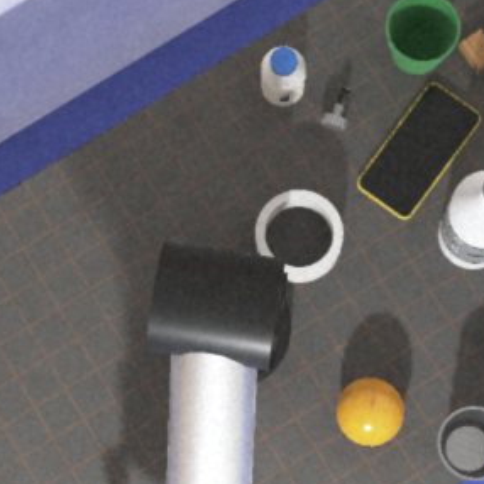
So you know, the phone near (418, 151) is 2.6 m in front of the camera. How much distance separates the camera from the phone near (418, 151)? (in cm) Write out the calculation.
Depth ≈ 260.0 cm (as stated)
No estimate is needed, so the answer is 260.0 cm.
